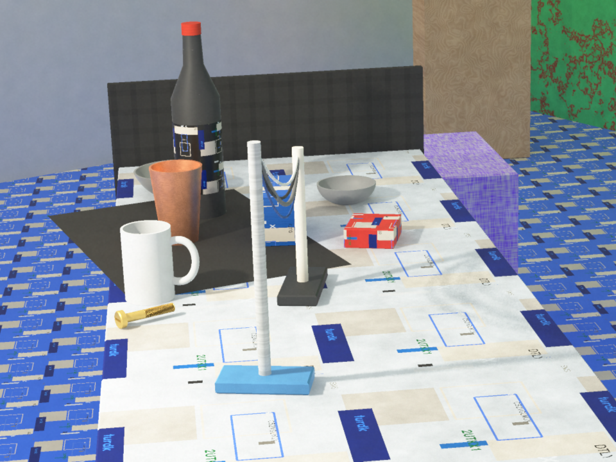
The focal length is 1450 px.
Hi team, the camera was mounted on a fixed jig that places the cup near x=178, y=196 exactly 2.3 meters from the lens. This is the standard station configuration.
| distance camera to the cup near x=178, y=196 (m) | 2.3 |
